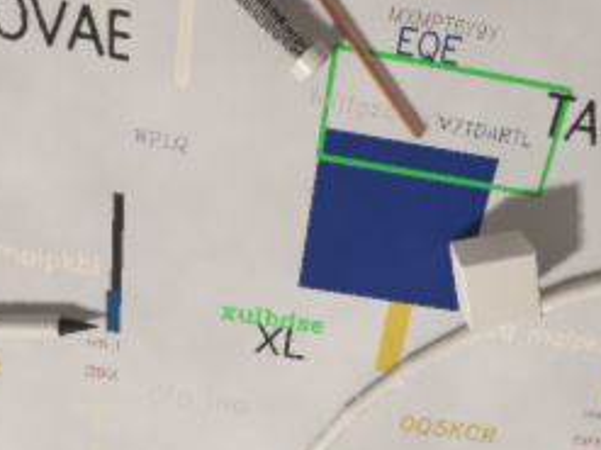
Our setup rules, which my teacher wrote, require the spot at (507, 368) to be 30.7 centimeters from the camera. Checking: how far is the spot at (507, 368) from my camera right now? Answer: 23.3 centimeters
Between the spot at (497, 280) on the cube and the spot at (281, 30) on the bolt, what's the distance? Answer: 10.2 centimeters
